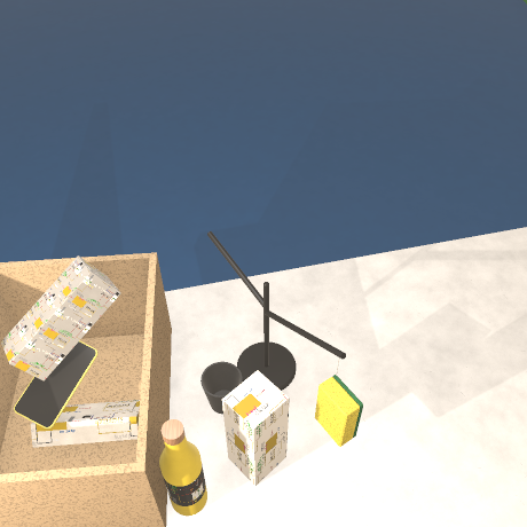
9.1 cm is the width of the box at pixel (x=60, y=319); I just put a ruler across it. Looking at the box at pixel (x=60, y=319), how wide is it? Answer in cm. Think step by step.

Actual size ~ 9.1 cm (from the question)
Answer: 9.1 cm
